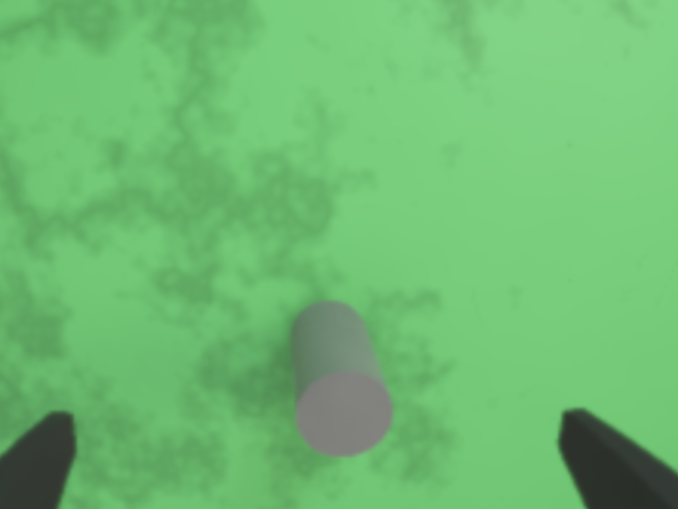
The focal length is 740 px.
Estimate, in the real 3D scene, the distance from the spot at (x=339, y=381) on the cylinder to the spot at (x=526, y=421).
13.9 cm.

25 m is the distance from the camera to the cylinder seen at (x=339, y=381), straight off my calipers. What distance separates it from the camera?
That 25 m doesn't fit this picture. I'd estimate 24.8 cm.

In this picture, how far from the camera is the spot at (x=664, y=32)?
30.4 cm.

